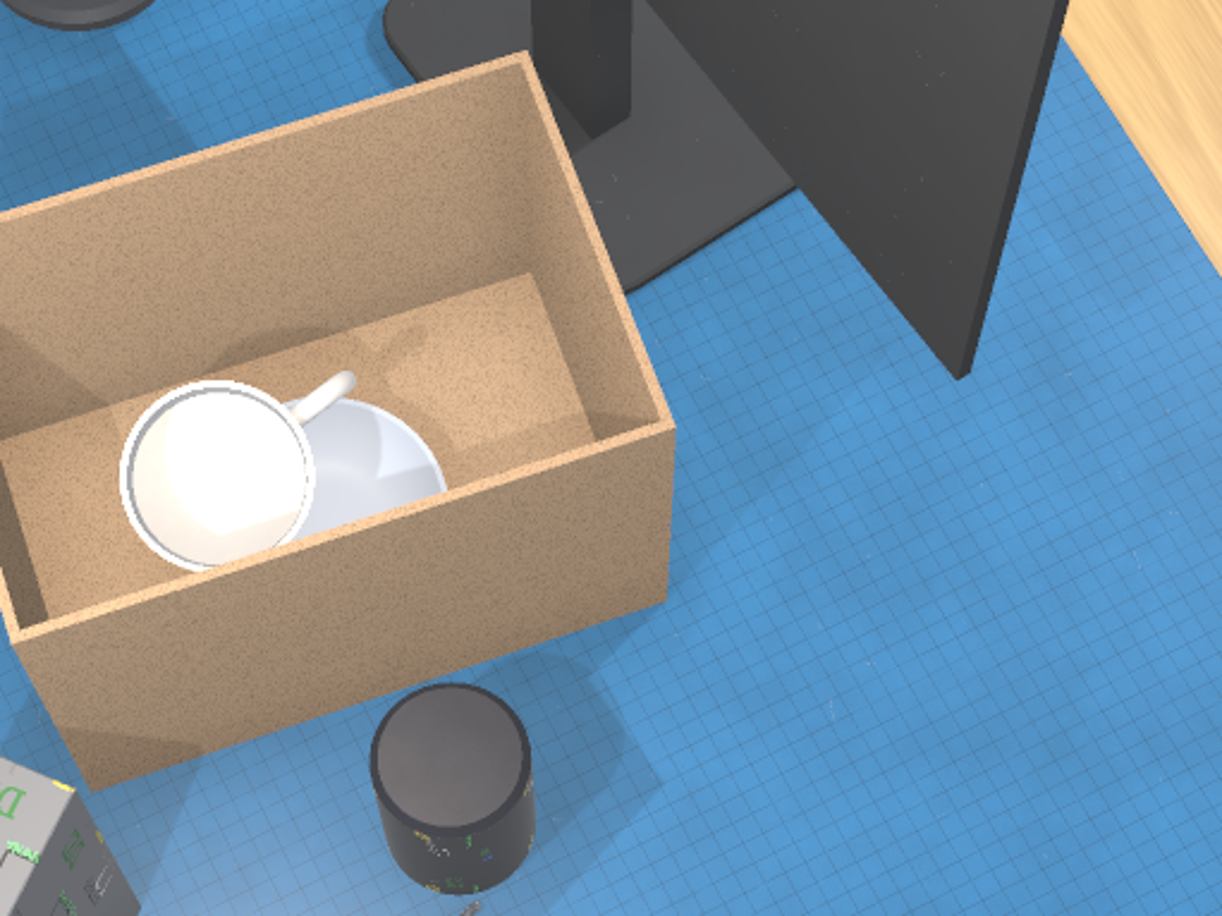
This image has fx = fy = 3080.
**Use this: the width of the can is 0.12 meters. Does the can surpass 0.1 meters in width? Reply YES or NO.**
YES.

